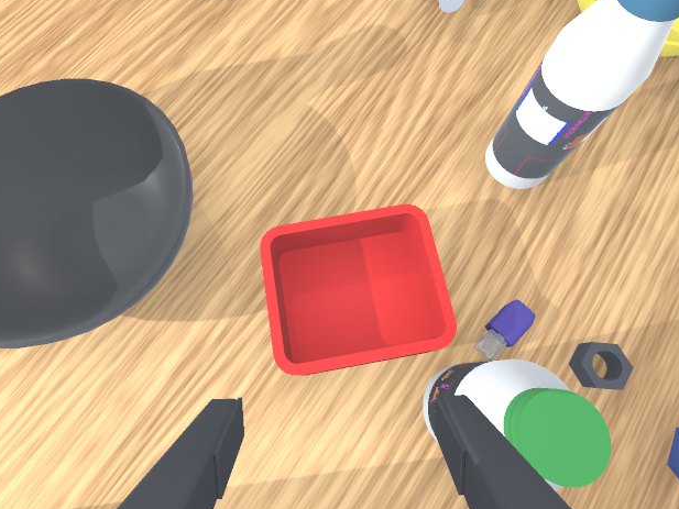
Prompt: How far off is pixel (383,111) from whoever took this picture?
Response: 294 millimetres from the camera.

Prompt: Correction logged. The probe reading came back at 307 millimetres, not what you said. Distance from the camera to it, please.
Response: Depth: 307 millimetres.

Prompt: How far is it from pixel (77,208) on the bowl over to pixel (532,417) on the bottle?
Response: Straight line: 311 millimetres.

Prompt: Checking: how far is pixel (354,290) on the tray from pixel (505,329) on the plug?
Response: 98 millimetres

